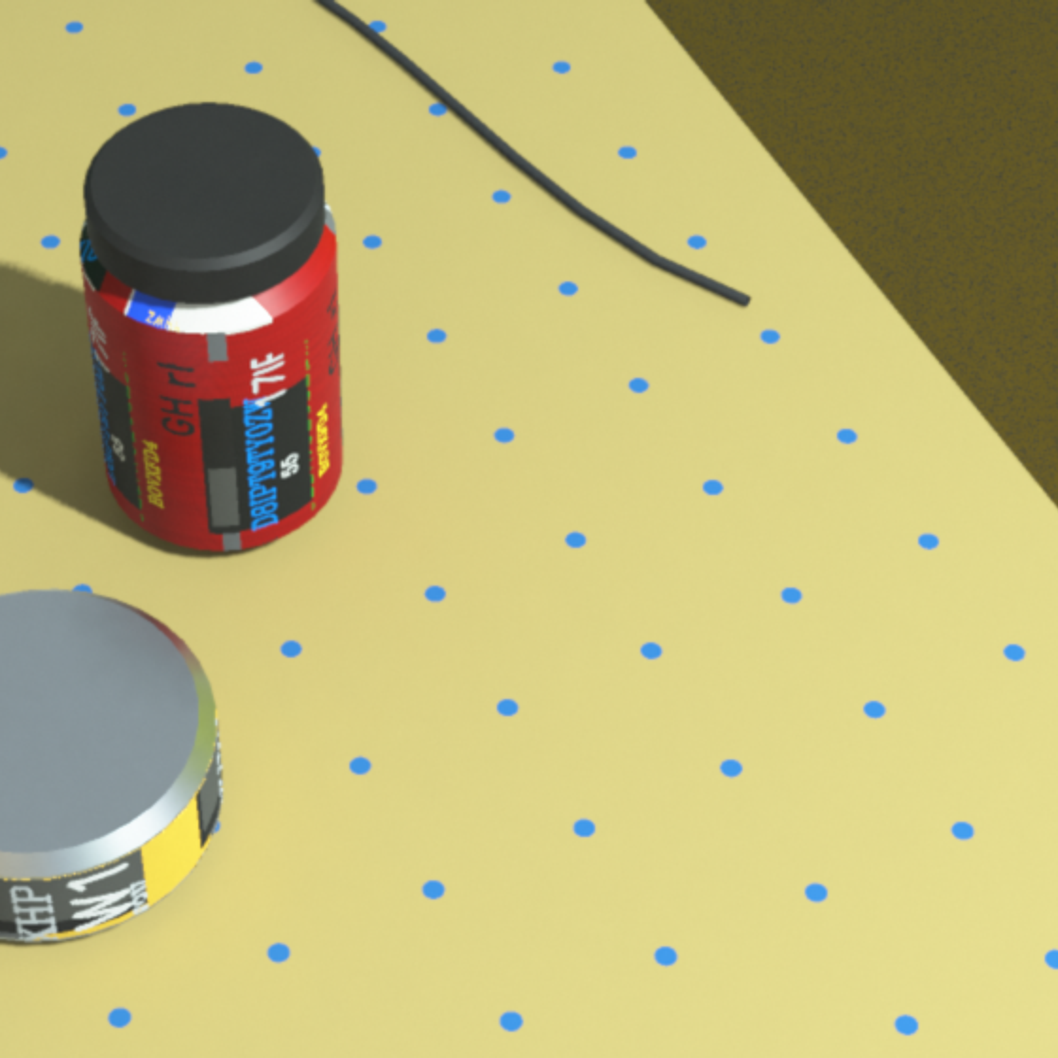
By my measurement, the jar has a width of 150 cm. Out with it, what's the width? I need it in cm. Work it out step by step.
150 cm can't be right, so I'll go by the picture.
Distance: about 76.4 cm
Edge pixels: (90, 333), (337, 319)
Span in pixels = sqrt((337 - 90)^2 + (333 - 319)^2) = 247 px
Focal length: about 3140 px
True span = distance * span in pixels / focal length = 76.4 * 247 / 3140 = 6.0 cm
